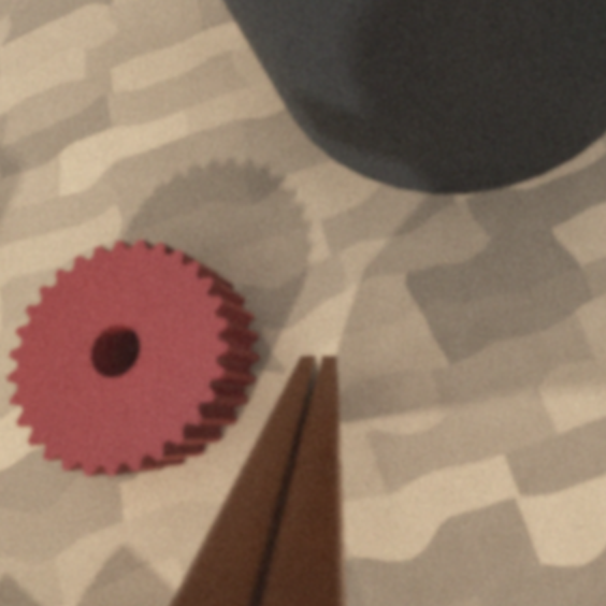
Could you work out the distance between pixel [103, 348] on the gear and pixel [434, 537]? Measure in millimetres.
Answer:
62 mm
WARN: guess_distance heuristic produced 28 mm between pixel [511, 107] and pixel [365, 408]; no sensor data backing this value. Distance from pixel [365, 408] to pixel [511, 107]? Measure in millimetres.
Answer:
Approximately 54 mm.
